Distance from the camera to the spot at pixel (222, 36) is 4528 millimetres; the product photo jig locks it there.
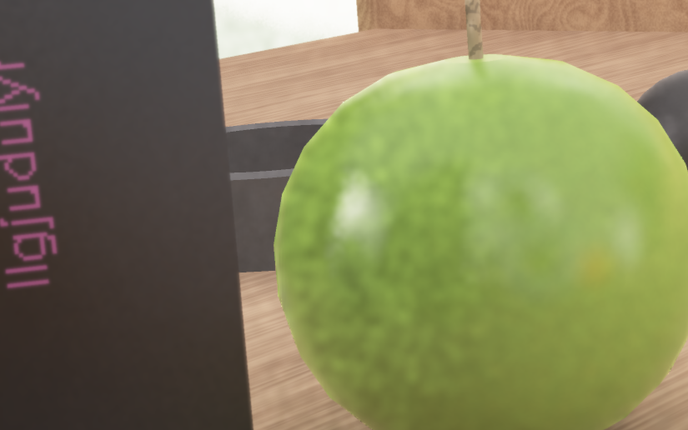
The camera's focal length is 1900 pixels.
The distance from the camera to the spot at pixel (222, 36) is 4528 millimetres.
